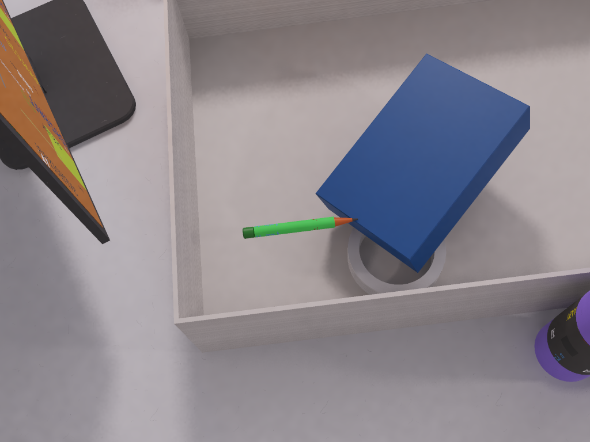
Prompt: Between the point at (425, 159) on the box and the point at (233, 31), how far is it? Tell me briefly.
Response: I'd say 32.9cm.

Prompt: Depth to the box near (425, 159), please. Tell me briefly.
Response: Roughly 58.9cm from the viewpoint.

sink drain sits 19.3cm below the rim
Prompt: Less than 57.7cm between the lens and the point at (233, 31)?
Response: No

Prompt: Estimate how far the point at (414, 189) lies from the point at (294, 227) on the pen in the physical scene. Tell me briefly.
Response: 11.8cm

